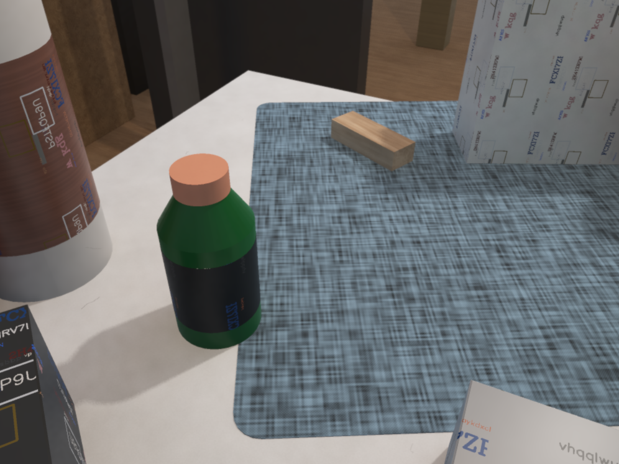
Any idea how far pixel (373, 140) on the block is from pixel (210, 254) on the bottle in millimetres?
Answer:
254mm
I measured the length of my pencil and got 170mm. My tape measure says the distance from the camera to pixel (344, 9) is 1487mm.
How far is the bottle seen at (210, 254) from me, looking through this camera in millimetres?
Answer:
285mm
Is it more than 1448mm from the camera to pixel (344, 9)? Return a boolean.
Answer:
true
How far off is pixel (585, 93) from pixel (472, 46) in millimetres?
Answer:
110mm
